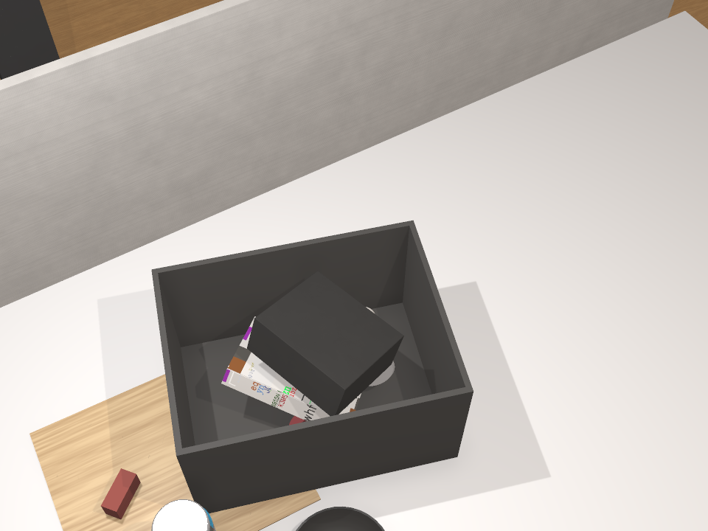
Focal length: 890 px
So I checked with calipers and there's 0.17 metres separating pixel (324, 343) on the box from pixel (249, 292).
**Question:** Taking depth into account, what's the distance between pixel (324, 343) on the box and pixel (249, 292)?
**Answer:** 0.17 metres

